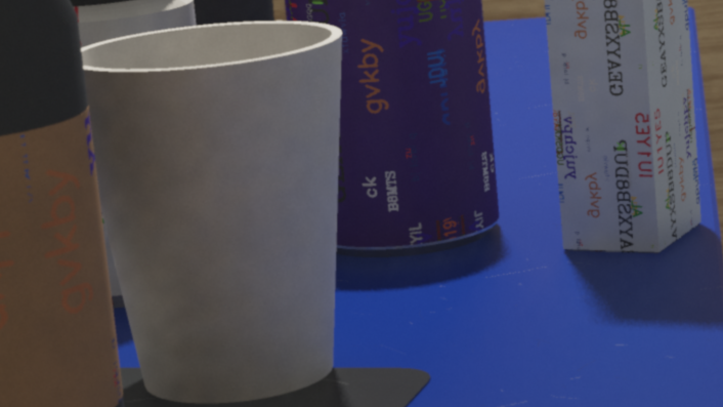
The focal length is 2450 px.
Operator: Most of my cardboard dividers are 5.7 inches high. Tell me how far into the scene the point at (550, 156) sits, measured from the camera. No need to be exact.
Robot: 42 inches
